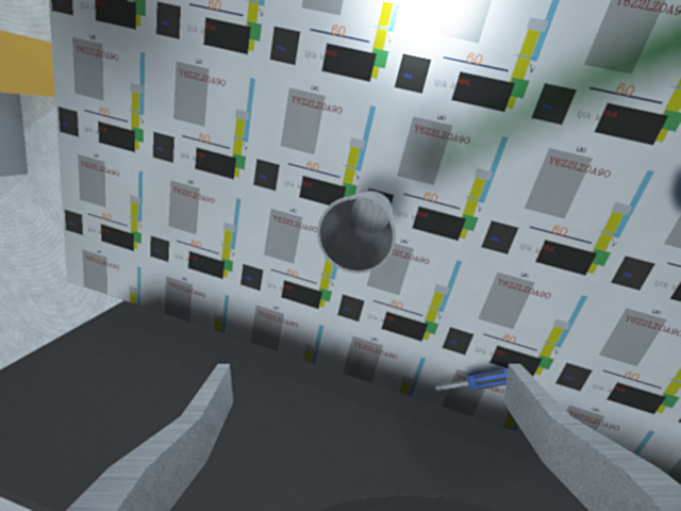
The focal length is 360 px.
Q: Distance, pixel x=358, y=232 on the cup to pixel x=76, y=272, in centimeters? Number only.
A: 51
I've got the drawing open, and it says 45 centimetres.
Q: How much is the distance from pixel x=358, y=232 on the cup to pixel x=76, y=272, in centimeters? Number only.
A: 45
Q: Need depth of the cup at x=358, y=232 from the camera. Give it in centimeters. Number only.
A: 42
